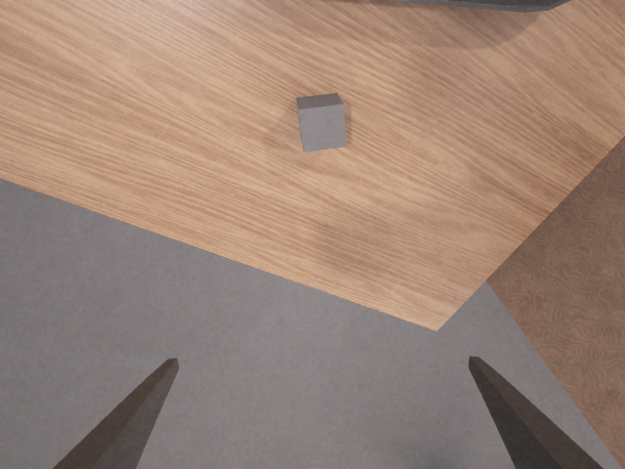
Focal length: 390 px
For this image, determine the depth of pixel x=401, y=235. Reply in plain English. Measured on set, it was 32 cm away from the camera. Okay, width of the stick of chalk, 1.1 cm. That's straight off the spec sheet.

32 cm, going by the figure you gave.

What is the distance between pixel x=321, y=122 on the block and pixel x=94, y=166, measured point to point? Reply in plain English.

It comes to 15.7 cm.

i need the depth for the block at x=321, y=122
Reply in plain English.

It's 23.4 cm away.

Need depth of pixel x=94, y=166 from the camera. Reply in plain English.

26.2 cm from the camera.

